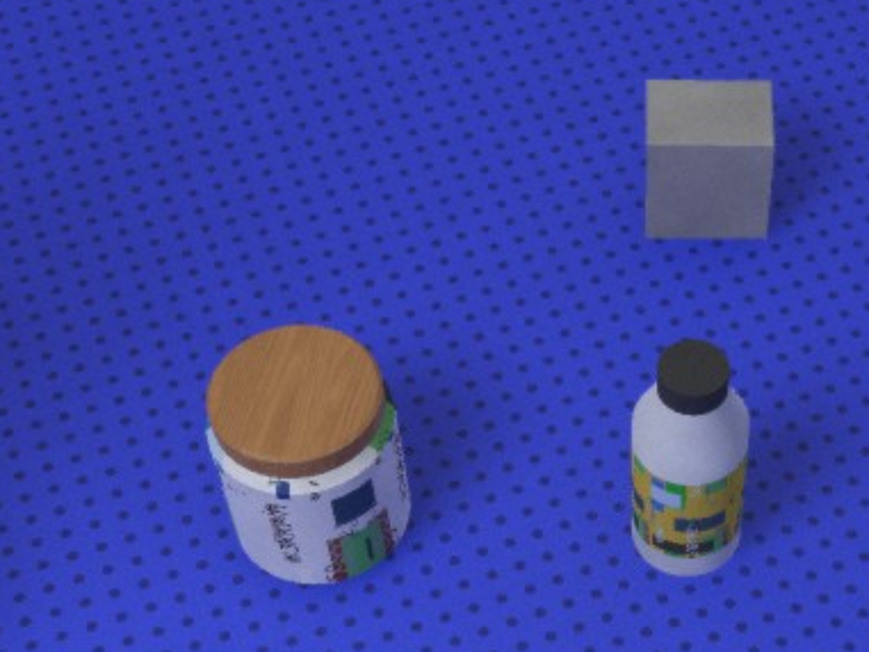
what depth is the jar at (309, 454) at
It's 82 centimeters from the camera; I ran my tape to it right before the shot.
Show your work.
Distance = 82.0 cm (as stated)
No estimate is needed, so the answer is 82.0 cm.
